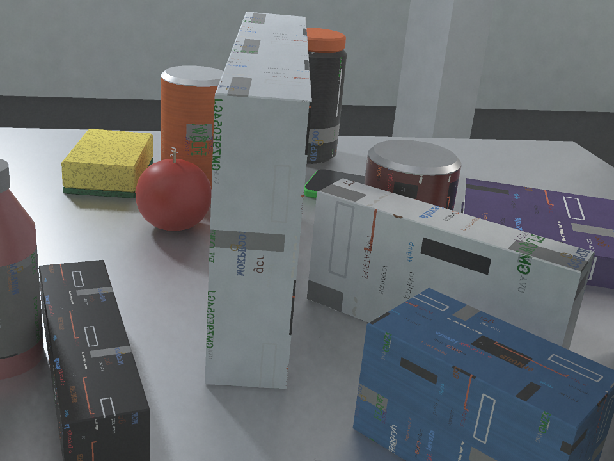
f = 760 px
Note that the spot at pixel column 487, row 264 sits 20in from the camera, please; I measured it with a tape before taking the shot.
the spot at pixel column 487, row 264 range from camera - 20in.
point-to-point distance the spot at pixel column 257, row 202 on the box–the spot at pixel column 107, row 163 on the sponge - 13.8in.
